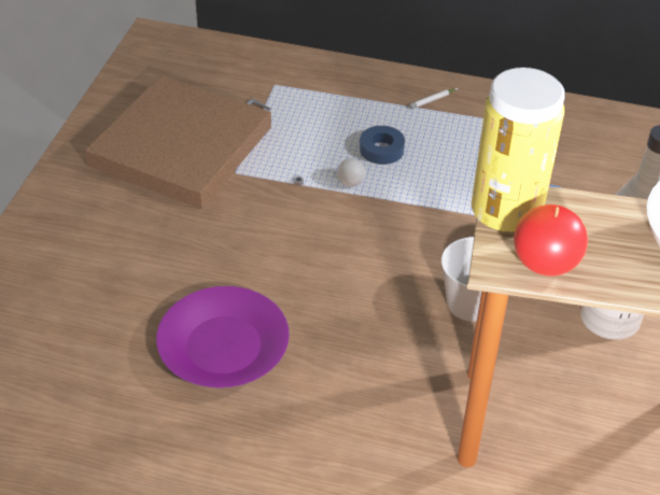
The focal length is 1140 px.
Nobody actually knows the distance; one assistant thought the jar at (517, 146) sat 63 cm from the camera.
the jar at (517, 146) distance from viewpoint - 103 cm
